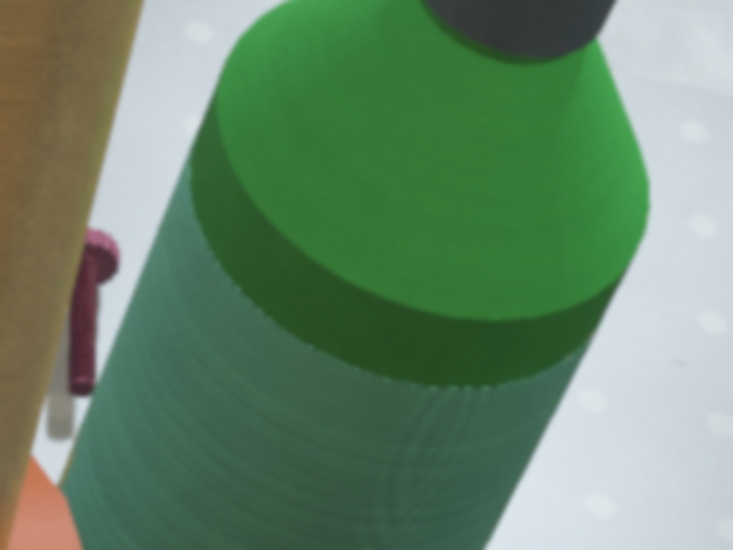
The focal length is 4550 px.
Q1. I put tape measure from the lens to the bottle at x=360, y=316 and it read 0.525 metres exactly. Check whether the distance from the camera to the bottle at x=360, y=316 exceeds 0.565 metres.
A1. no

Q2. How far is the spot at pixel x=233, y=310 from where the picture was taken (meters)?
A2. 0.536 metres

